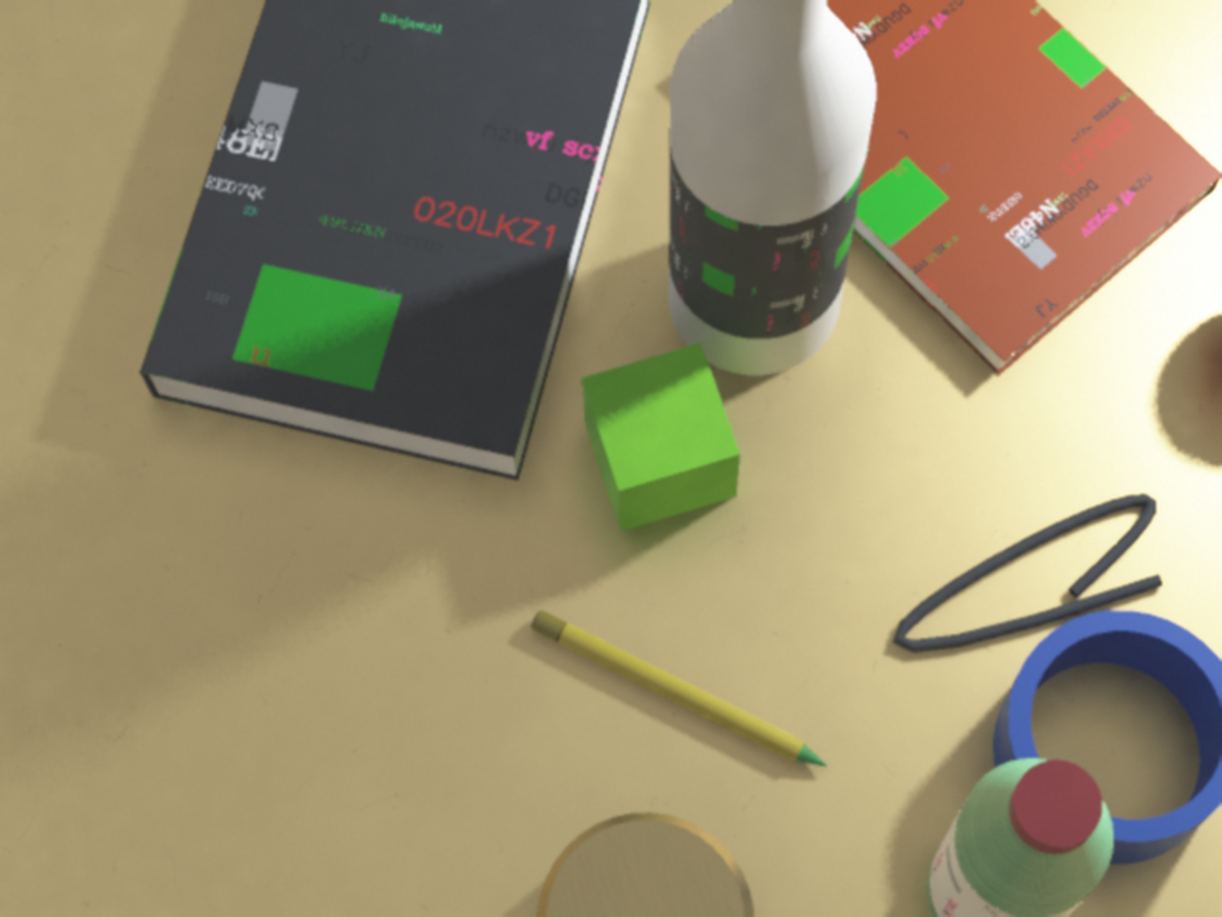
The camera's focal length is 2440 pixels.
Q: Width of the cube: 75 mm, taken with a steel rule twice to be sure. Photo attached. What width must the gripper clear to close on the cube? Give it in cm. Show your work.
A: Physical size = 7.5 cm, as given
Answer: 7.5 cm
